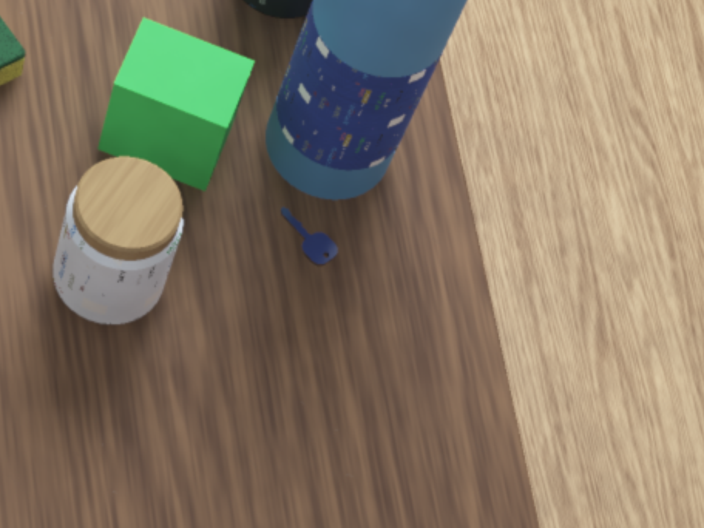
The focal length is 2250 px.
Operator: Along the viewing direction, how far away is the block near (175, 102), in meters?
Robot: 1.43 m
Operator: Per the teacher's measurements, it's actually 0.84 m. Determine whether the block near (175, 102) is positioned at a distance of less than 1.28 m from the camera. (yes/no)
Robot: yes
